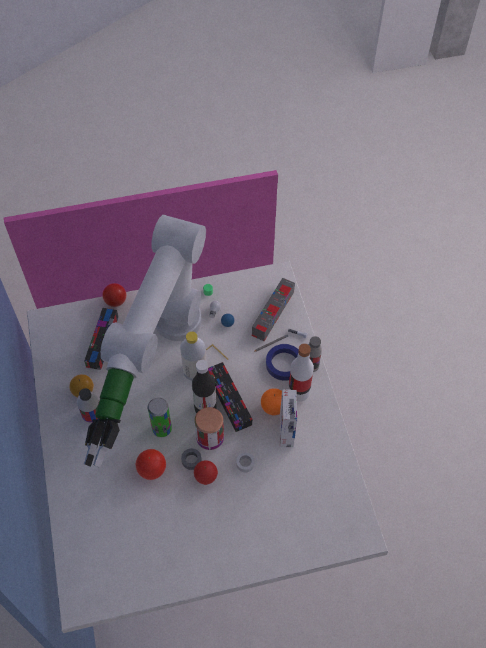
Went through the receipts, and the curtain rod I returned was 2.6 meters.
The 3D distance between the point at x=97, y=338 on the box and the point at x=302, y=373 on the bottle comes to 0.6 meters.
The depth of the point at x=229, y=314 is 2.3 meters.
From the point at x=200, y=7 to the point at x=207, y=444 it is 3.29 meters.
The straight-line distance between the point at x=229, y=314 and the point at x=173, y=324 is 0.16 meters.
